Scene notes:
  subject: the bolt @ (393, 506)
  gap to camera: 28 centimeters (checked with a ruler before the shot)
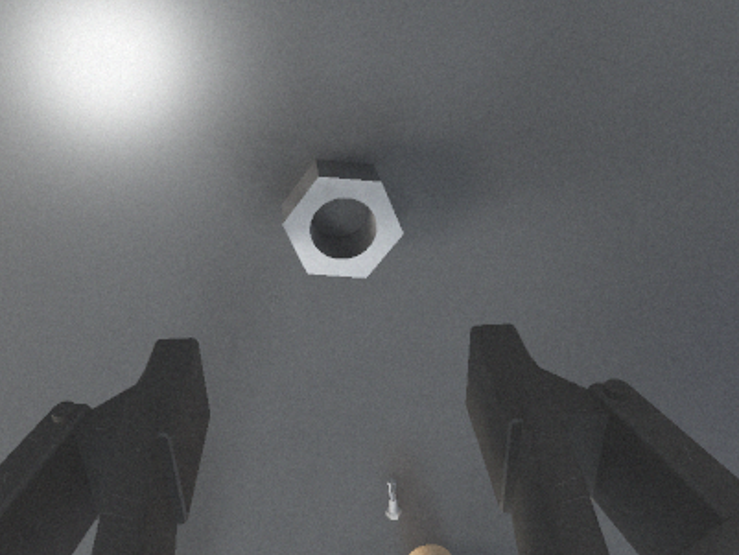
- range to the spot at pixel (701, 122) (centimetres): 21.6
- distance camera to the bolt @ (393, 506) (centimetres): 28
